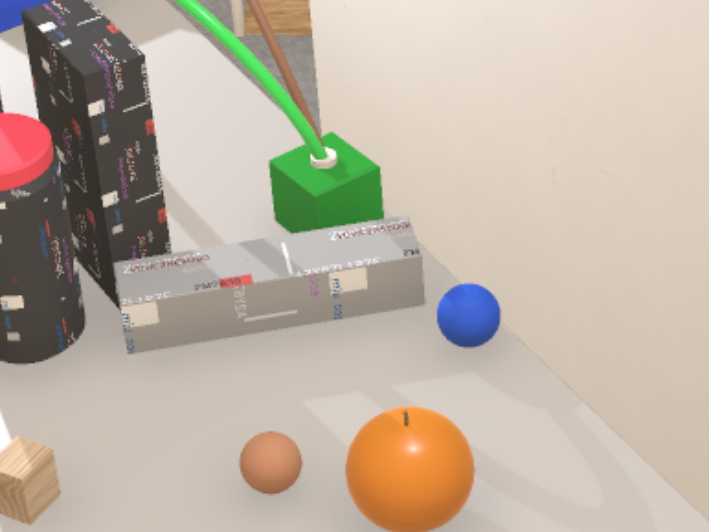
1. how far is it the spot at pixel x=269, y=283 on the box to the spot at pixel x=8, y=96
0.36 metres
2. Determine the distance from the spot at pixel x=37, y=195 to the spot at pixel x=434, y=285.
0.27 metres
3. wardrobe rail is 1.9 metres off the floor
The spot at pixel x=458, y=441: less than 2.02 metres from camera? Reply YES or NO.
YES
